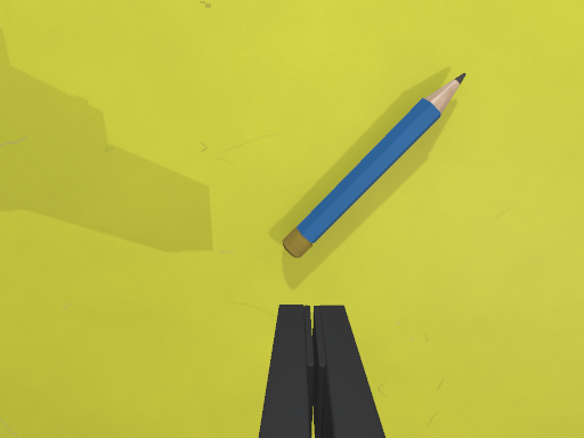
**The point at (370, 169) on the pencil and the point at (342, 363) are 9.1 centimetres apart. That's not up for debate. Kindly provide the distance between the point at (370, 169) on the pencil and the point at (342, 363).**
9.1 centimetres

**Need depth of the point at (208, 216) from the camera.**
The depth is 18.1 centimetres.

